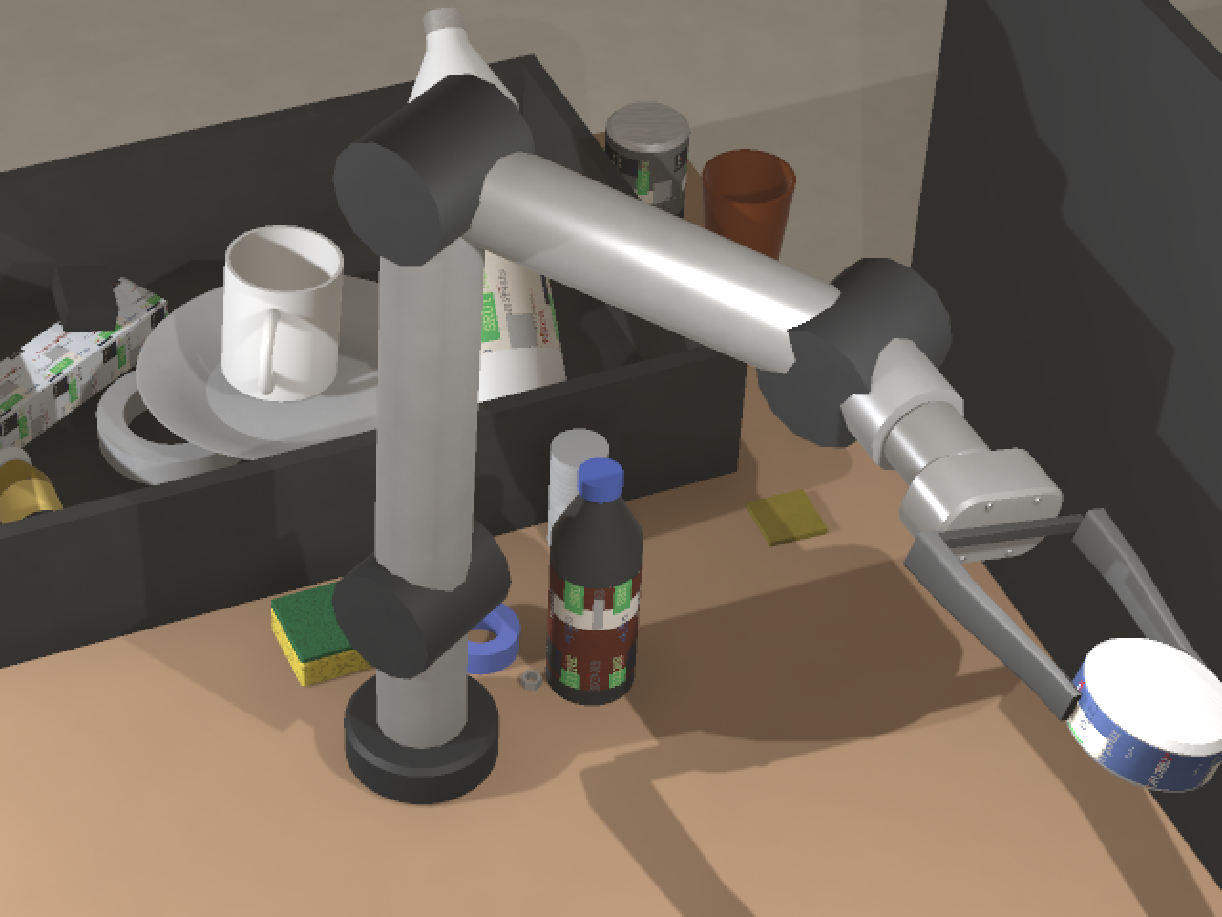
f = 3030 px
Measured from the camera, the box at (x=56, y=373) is 2.28 m away.
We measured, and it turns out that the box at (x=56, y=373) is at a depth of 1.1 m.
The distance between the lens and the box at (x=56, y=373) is 1.1 m.
